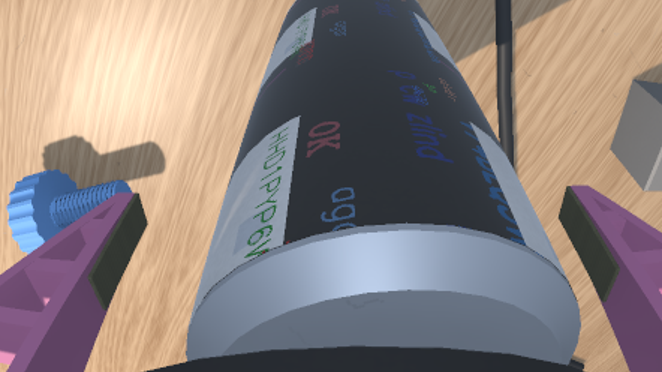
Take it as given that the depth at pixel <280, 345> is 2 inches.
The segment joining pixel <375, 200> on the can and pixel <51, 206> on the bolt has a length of 7.3 inches.
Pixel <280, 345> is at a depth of 2 inches.
